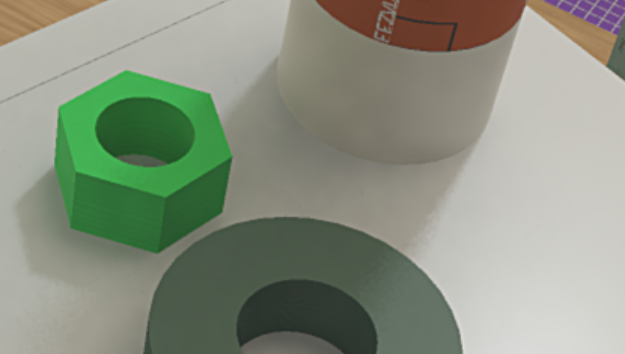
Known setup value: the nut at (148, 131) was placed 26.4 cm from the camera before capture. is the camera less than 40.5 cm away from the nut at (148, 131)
Yes.
